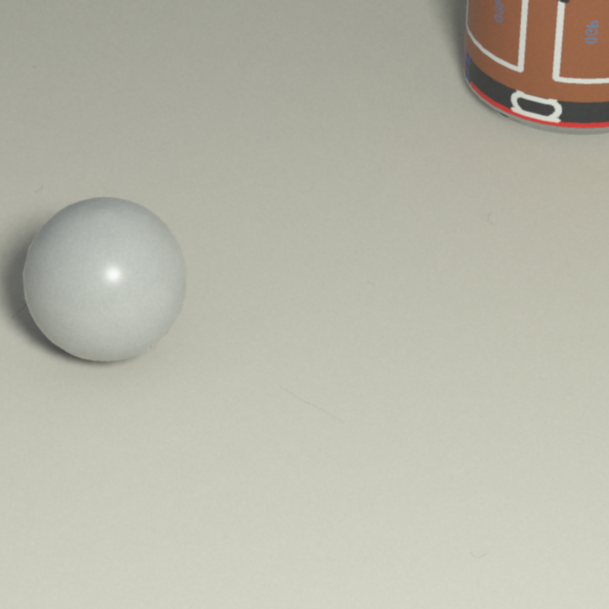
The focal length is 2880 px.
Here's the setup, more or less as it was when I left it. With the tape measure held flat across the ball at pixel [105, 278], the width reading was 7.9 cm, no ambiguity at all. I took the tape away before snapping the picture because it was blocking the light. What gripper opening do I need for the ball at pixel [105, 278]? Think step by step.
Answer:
Actual size = 7.9 cm, as given
There's nothing to calculate: the width is 7.9 cm.
